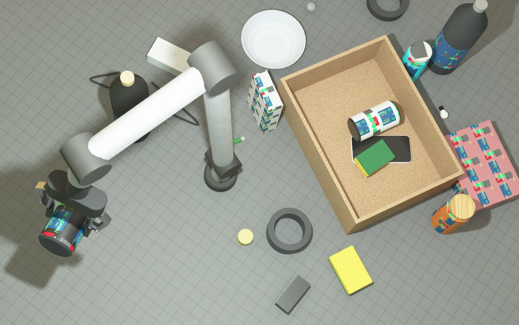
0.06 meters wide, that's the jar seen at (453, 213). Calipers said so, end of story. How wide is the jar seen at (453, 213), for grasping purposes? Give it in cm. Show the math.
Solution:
Real size ≈ 6.0 cm (given)
Answer: 6.0 cm
